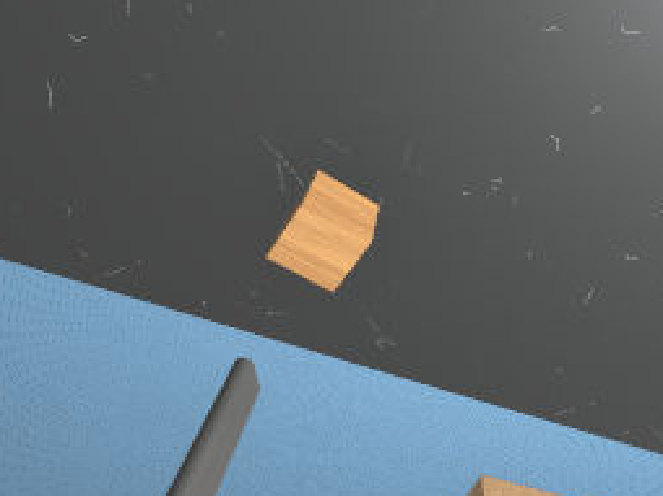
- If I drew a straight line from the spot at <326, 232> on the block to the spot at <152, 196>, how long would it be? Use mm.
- I'd say 72 mm.
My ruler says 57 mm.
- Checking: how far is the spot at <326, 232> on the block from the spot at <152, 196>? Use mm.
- Straight line: 57 mm.
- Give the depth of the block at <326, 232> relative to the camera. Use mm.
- 144 mm from the camera.
